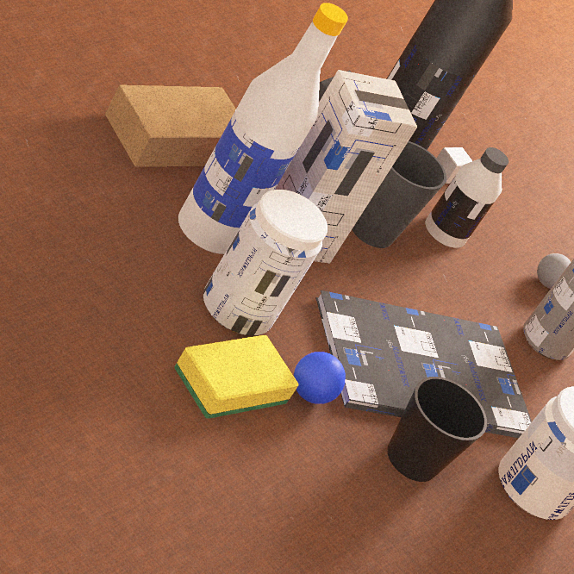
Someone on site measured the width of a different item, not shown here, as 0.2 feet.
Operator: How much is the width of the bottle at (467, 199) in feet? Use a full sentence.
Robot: The true width of the bottle at (467, 199) is 0.2 feet.
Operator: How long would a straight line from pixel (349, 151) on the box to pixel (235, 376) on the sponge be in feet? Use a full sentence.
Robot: Taking depth into account, pixel (349, 151) on the box and pixel (235, 376) on the sponge are 0.9 feet apart.
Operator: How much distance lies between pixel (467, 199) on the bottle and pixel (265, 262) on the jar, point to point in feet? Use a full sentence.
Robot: A straight line from pixel (467, 199) on the bottle to pixel (265, 262) on the jar would be 1.3 feet long.
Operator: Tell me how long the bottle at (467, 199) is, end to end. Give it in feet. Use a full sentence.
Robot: The longest visible dimension of the bottle at (467, 199) is 0.4 feet.
